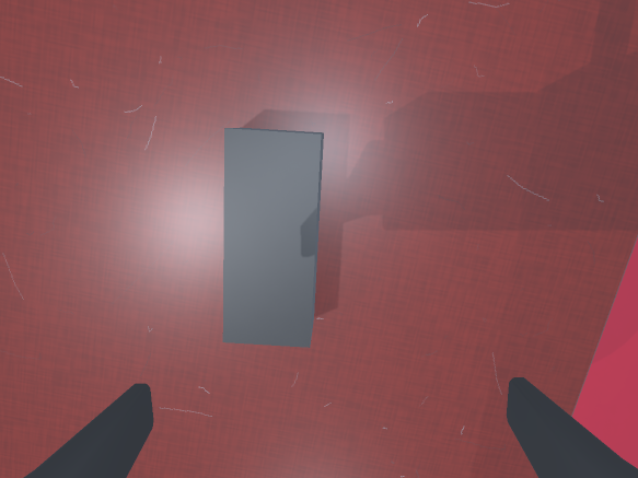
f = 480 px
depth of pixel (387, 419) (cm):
32.3
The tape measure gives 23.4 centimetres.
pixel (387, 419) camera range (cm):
23.4
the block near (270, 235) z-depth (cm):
18.4
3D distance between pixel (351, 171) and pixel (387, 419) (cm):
12.1
